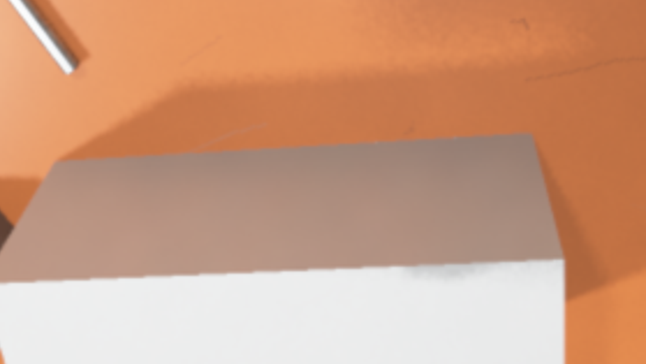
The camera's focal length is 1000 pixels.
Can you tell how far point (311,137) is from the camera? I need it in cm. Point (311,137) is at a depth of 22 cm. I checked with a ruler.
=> 22 cm
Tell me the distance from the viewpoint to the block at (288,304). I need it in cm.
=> about 18.5 cm
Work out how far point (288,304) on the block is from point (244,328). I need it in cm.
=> about 1 cm
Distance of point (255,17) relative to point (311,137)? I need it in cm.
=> about 3.1 cm
